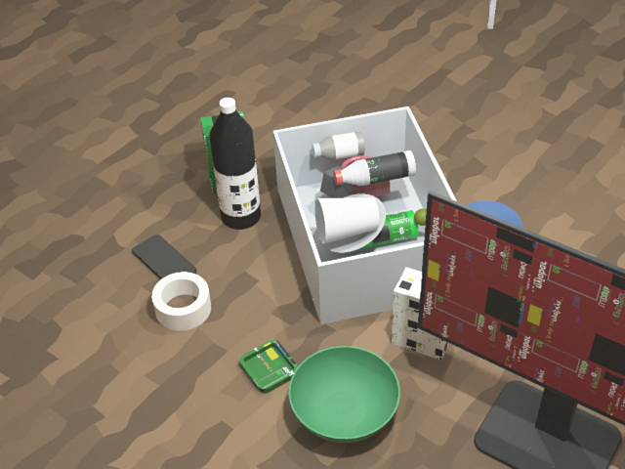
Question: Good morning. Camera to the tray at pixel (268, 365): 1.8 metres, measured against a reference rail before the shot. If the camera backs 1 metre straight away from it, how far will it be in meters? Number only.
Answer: 2.8

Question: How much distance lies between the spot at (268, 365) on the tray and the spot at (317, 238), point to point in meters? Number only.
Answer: 0.34

